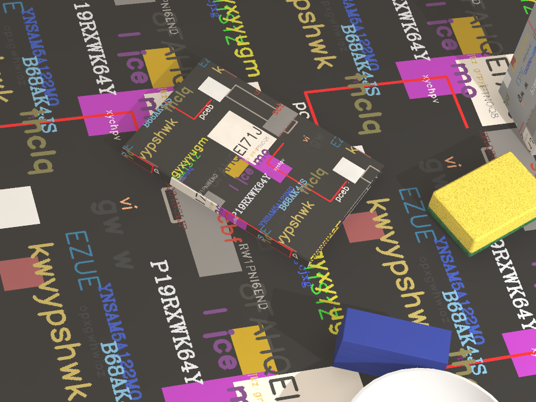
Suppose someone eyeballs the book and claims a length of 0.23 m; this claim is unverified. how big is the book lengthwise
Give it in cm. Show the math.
Distance ≈ 222.3 cm
Edge pixels: (161, 104), (346, 217)
Size in the image = √((346 - 161)² + (217 - 104)²) = 217 px
Focal length ≈ 2170 px
Actual size = distance · size in the image / focal length = 222.3 · 217 / 2170 = 22.2 cm
